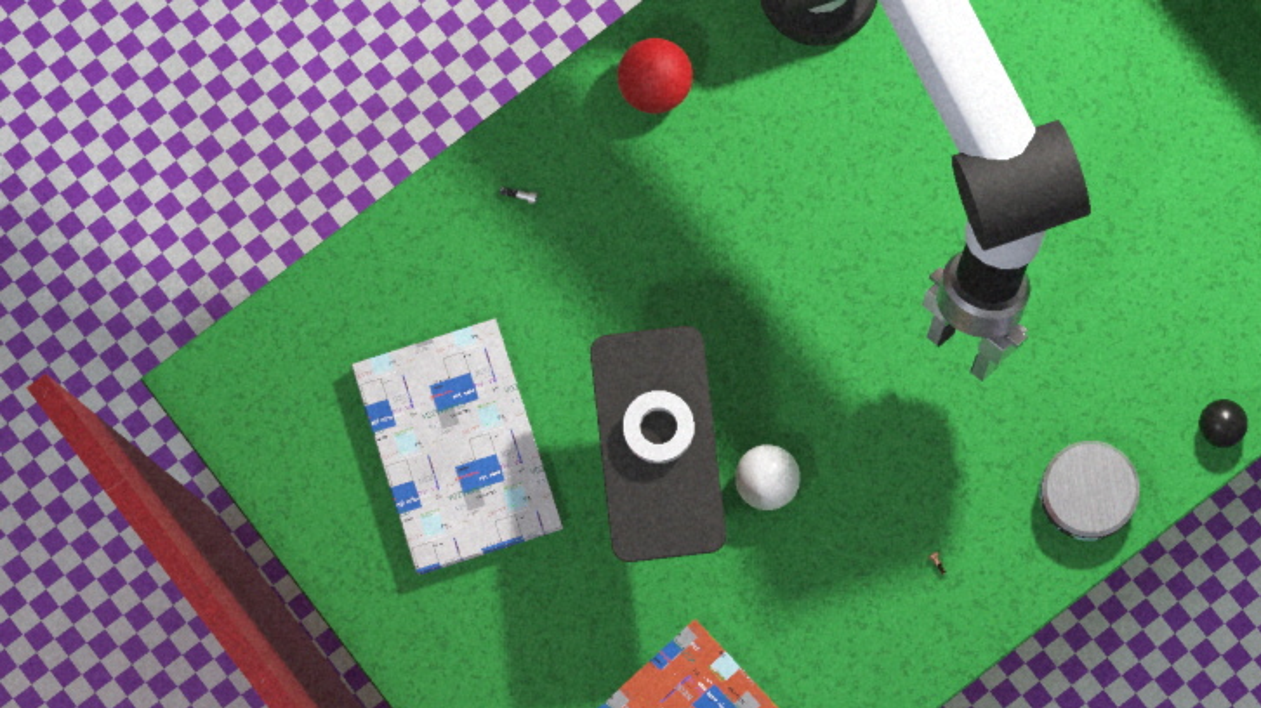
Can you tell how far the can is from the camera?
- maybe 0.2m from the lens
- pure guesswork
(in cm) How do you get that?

Real size ≈ 8.4 cm
Endpoints: (1041, 491), (1138, 491)
Apparent size = 1138 − 1041 = 97 px
Focal length ≈ 3610 px
Depth = focal length × real size ÷ apparent size = 3610 × 8.4 ÷ 97 = 312.6 cm
